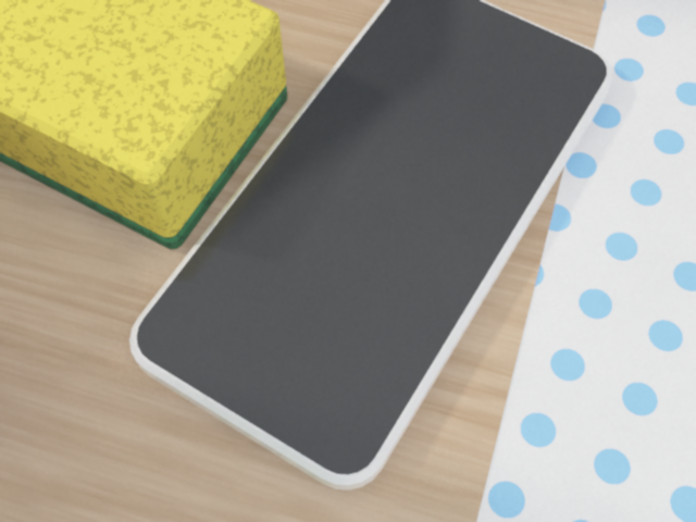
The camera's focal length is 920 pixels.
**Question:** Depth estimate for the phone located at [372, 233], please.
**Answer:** Roughly 9.5 inches

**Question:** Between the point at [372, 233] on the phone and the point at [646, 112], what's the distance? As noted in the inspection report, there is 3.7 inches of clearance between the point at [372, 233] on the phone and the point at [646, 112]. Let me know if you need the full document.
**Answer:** 3.7 inches

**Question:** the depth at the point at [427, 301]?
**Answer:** Roughly 9.3 inches

